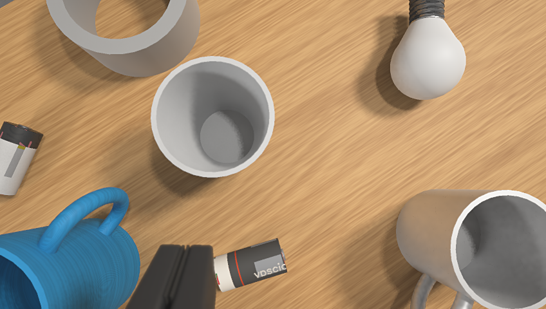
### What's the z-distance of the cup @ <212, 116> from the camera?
27.3 centimeters

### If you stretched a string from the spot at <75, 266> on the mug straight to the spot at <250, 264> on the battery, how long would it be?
11 centimeters

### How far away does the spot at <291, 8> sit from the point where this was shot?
28.8 centimeters

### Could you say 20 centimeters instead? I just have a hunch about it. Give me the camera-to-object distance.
28.8 centimeters

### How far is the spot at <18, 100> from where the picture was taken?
27.3 centimeters

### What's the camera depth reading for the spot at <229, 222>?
26.9 centimeters

